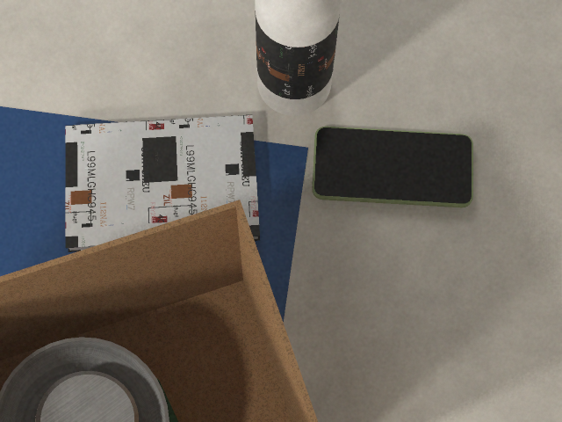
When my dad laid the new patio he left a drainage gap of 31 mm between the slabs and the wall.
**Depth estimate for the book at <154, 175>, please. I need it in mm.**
1068 mm

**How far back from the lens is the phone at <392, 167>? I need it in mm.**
1080 mm

